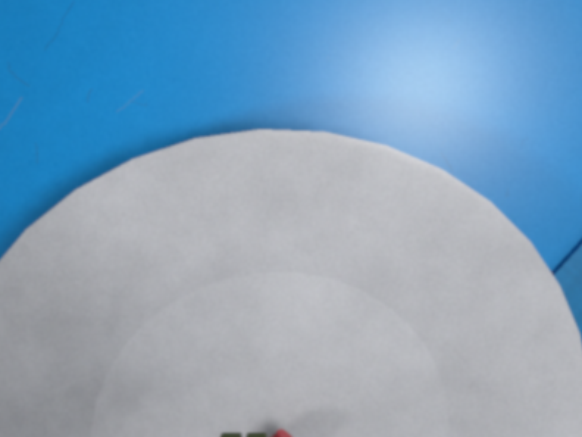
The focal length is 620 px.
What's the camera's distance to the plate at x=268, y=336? 22.1 centimeters
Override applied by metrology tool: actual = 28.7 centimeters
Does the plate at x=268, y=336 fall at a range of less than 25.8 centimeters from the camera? no
